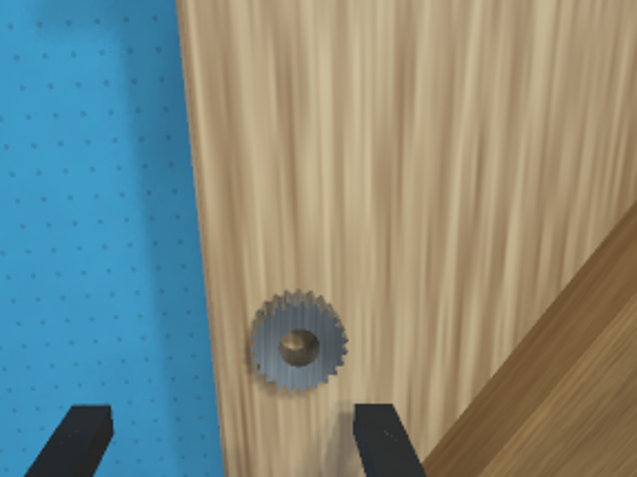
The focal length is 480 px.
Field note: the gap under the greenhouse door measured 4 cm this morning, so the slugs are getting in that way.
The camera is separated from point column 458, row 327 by 18 cm.
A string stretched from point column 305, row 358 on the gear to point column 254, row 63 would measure 10 cm.
